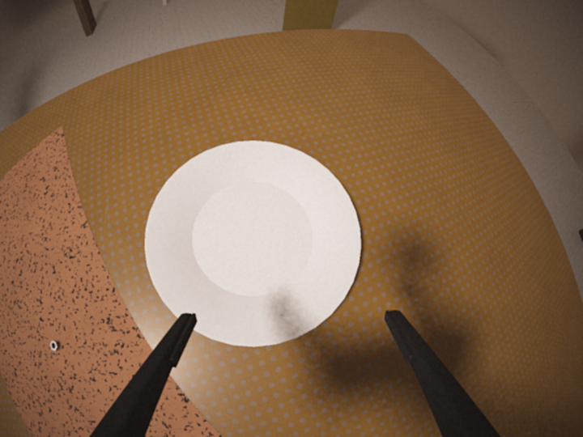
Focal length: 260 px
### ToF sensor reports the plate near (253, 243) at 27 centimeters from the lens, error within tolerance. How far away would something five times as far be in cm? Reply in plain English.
That would be 135 cm.

